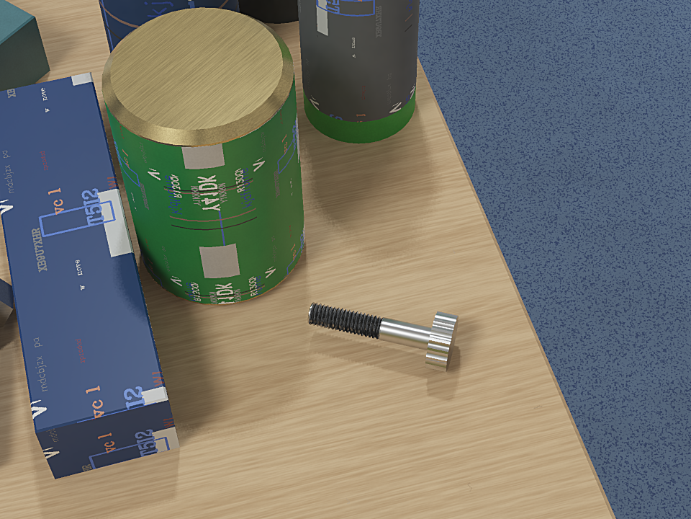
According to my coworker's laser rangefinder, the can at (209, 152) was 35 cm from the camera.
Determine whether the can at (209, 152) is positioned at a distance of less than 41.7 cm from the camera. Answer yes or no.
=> yes
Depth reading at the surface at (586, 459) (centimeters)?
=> 37.6 cm
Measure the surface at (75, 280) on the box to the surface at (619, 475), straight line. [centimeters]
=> 71 cm
